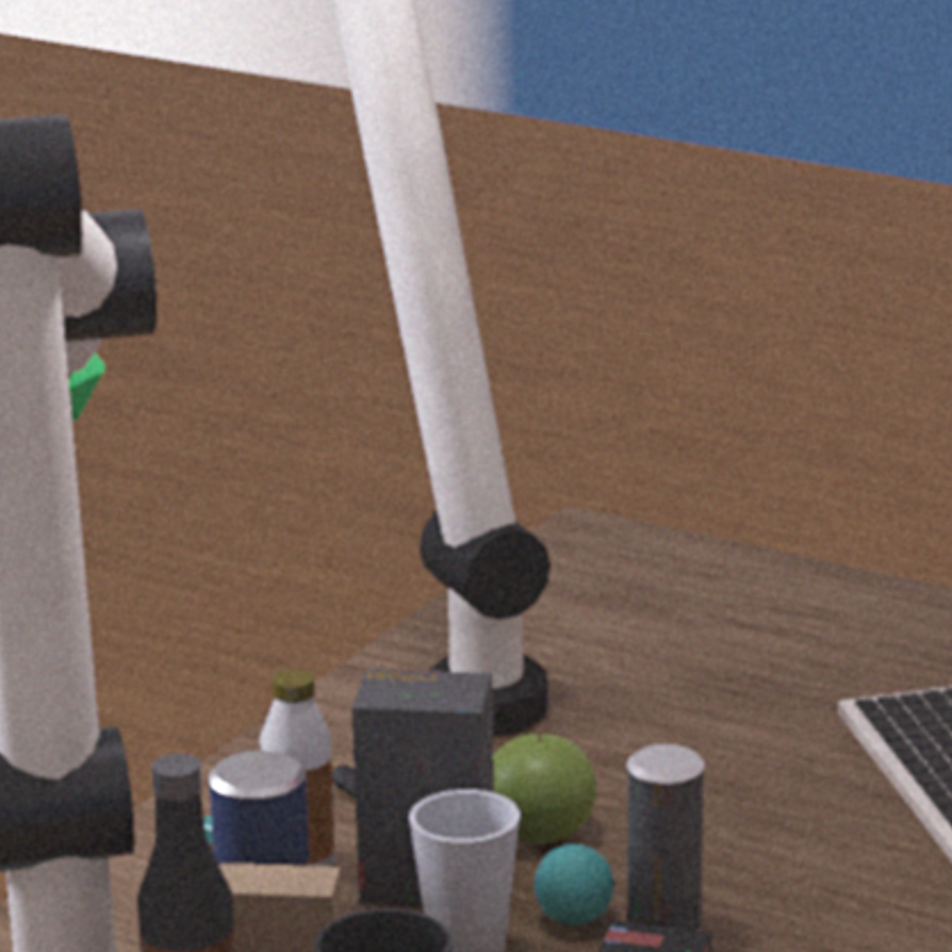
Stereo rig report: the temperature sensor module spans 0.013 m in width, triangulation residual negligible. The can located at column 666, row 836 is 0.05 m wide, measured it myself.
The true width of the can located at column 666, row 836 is 0.05 m.
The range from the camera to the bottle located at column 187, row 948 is 1.96 m.
